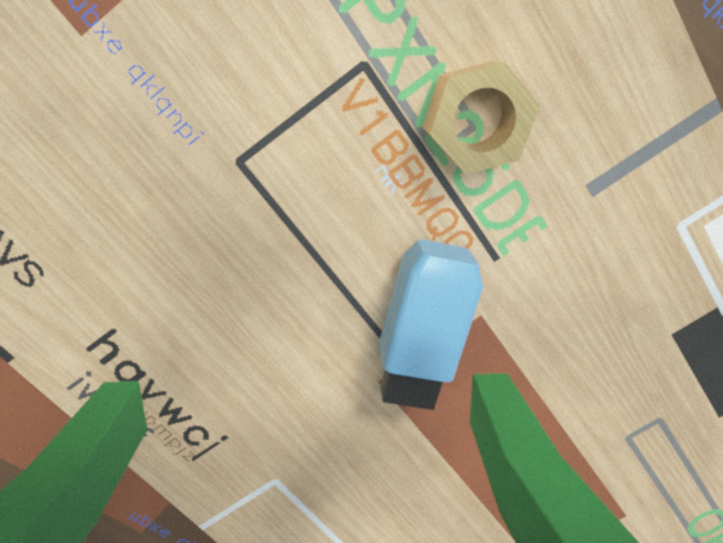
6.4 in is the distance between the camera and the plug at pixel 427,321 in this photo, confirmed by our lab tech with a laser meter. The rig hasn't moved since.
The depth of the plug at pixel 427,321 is 6.4 in.
